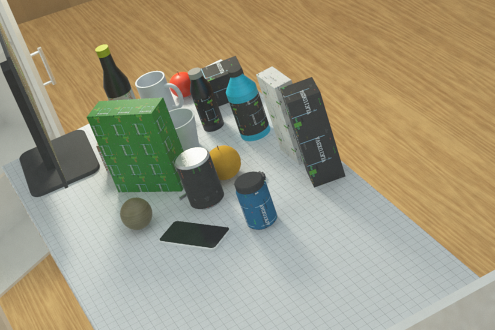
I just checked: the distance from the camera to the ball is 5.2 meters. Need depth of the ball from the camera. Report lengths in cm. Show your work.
Distance from the camera ≈ 520.0 cm, as given
No estimate is needed, so the answer is 520.0 cm.
